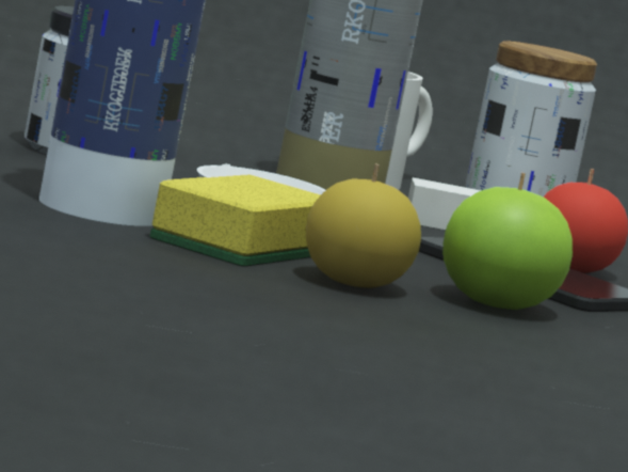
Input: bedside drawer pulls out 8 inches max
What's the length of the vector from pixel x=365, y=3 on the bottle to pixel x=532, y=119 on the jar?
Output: 5.7 inches
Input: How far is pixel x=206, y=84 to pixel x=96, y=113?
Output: 29 inches
